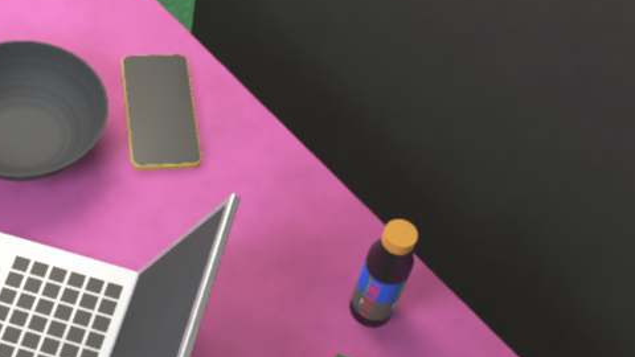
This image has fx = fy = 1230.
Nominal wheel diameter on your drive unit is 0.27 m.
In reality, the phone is 0.07 m wide.
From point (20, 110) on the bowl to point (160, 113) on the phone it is 0.15 m.
